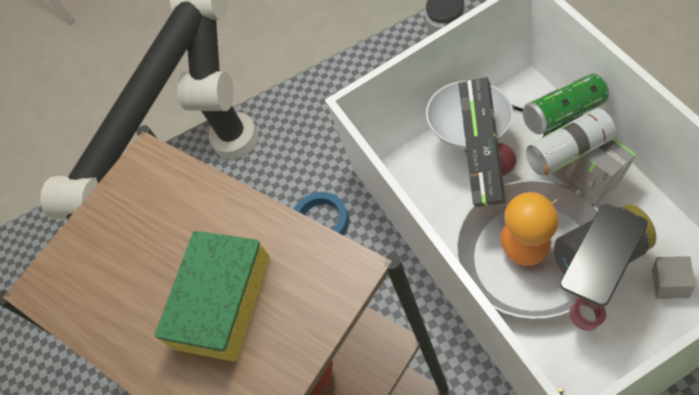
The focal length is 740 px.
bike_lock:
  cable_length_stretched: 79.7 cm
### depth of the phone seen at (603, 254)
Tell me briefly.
It's roughly 101.2 cm from the lens.

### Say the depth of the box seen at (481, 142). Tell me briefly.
The box seen at (481, 142) sits about 113.8 cm away.

